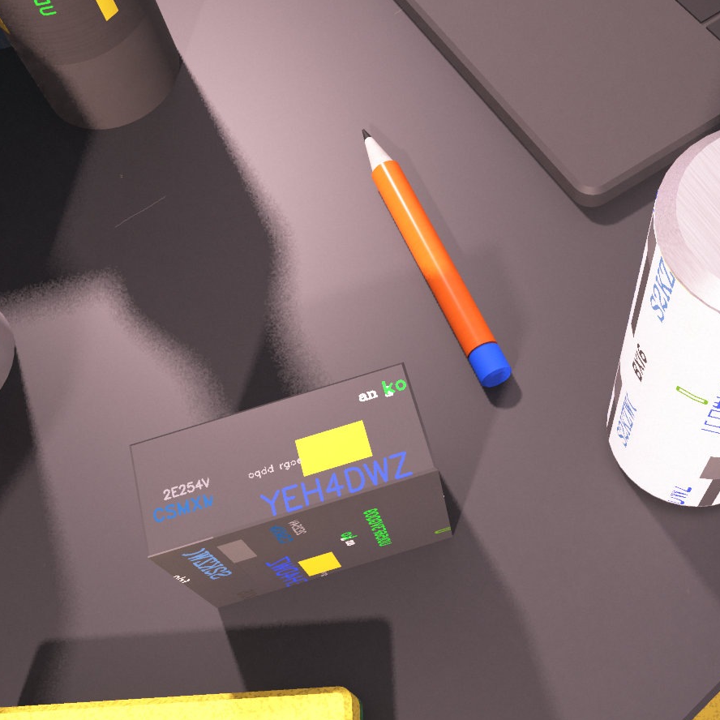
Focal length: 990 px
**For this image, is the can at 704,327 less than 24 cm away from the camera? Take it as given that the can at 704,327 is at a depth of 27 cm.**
No.

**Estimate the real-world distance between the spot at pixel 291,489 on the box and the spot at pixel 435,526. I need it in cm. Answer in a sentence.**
As the crow flies, the spot at pixel 291,489 on the box to the spot at pixel 435,526 is 8 cm.

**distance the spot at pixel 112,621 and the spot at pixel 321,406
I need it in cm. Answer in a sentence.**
Measured in 3D, the distance from the spot at pixel 112,621 to the spot at pixel 321,406 is 15 cm.

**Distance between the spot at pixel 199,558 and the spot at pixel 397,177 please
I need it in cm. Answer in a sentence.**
Between the spot at pixel 199,558 and the spot at pixel 397,177, the distance is 21 cm.

